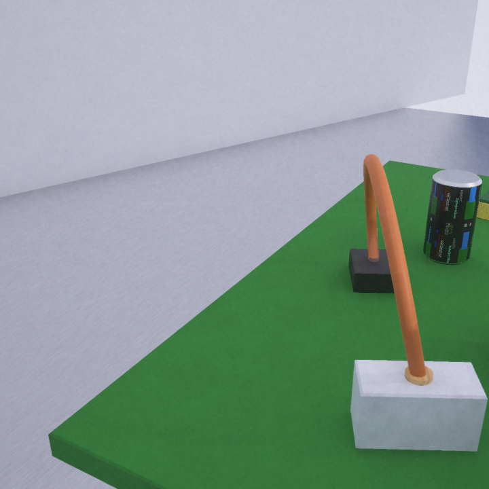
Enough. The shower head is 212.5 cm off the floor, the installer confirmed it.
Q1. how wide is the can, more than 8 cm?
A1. No

